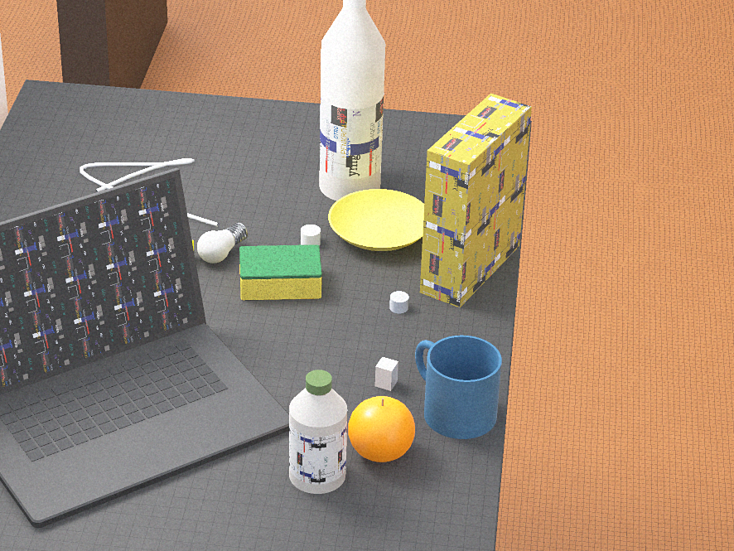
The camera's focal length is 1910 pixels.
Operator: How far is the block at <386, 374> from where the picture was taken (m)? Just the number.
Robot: 2.37
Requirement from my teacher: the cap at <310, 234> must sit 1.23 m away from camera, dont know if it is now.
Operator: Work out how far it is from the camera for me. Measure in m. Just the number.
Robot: 2.61
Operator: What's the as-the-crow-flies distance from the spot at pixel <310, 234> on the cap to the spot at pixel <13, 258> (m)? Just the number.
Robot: 0.47
